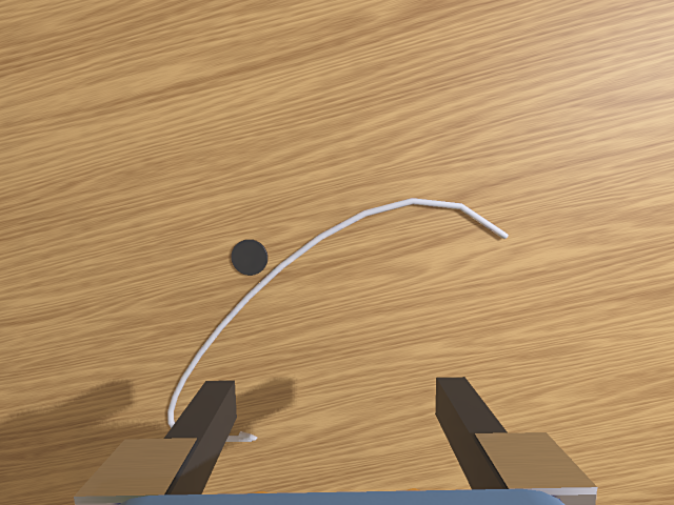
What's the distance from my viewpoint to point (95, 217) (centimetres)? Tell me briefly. Depth: 21 cm.
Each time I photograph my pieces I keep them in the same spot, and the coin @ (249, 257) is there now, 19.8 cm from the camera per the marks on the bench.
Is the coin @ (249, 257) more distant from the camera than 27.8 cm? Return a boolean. false
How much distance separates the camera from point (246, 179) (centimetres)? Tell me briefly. The camera is 19.3 cm from point (246, 179).
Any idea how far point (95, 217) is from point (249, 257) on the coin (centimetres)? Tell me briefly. I get 9.3 cm.
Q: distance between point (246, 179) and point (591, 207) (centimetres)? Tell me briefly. It comes to 19.1 cm.
